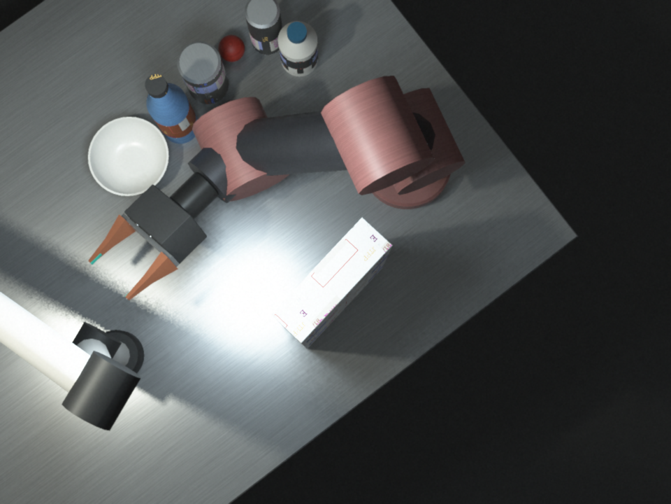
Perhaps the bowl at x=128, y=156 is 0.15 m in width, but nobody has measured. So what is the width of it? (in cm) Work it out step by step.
Depth ≈ 159.8 cm
Opposite edges: (88, 156), (168, 156)
Apparent size = 168 - 88 = 80 px
Focal length ≈ 1020 px
Real size = depth * apparent size / focal length = 159.8 * 80 / 1020 = 12.5 cm
